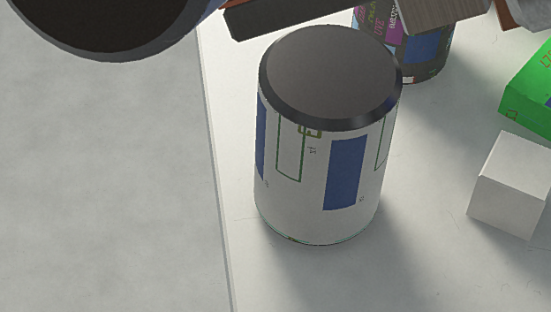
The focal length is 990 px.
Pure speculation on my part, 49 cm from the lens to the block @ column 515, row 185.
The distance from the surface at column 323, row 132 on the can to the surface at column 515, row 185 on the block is 13 cm.
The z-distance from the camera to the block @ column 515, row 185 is 55 cm.
